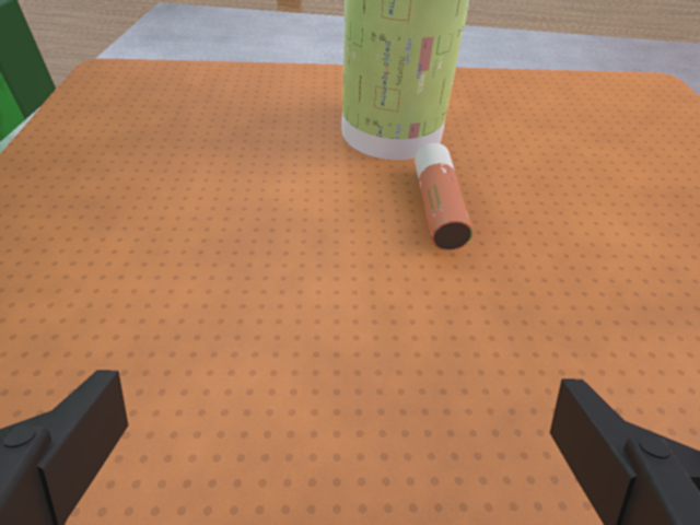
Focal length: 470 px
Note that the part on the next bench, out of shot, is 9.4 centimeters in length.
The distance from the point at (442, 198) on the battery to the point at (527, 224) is 5.6 centimeters.
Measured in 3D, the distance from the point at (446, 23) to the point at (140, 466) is 24.8 centimeters.
